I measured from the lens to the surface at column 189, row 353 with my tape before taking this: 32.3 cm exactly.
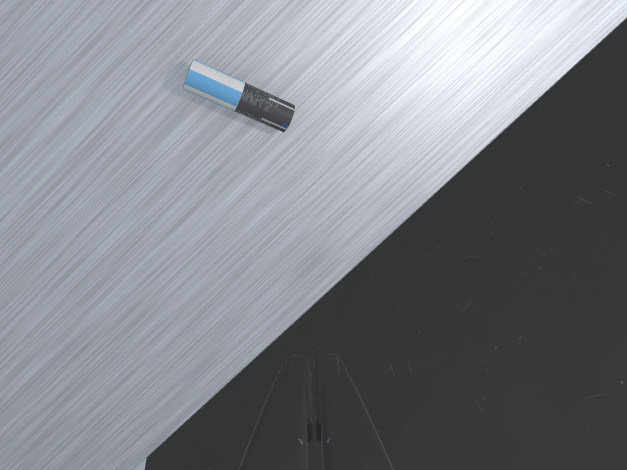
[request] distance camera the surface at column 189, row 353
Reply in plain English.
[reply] Using the given value, 32.3 cm.
